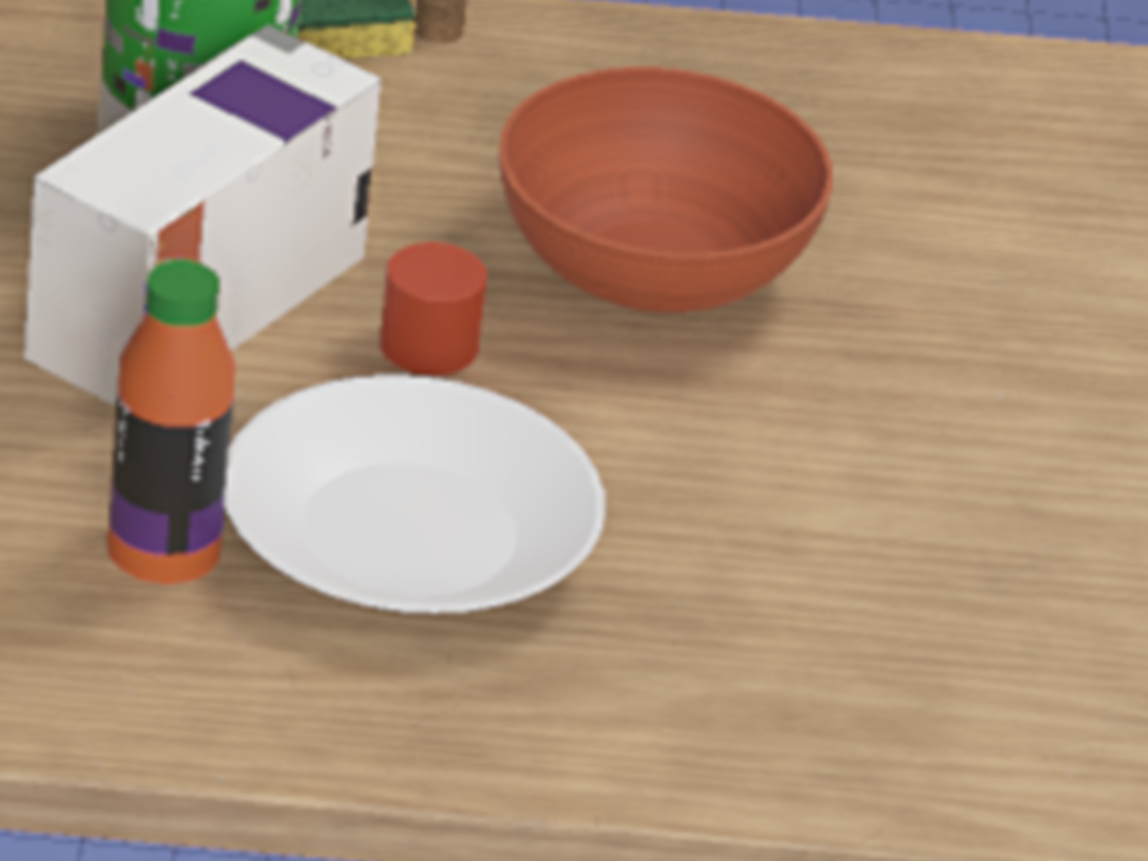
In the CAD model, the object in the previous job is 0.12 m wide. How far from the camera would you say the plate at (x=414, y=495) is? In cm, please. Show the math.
Actual size ≈ 15.7 cm
Opposite edges: (229, 495), (600, 495)
Size in the image = 600 - 229 = 371 px
Focal length ≈ 6170 px
Depth = focal length · actual size / size in the image = 6170 · 15.7 / 371 = 261.1 cm
